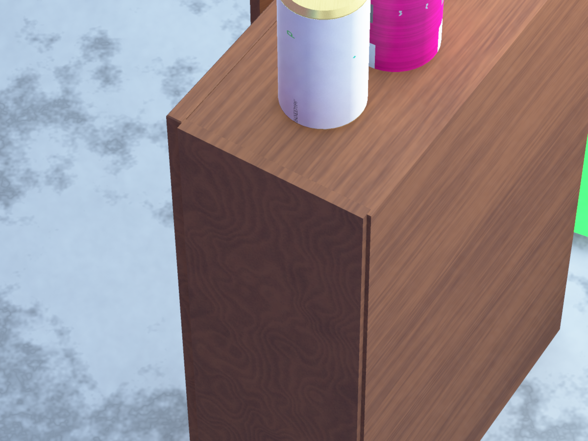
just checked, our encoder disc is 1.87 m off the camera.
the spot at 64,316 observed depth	2.22 m.
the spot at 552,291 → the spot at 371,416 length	0.39 m.
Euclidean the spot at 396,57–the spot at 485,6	0.11 m.
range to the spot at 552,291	2.11 m.
